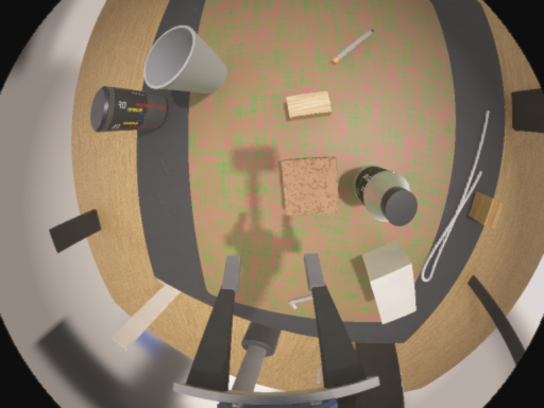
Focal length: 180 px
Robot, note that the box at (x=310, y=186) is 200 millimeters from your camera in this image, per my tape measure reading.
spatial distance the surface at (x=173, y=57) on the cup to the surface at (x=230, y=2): 153 millimeters
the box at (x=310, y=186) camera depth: 200 millimeters
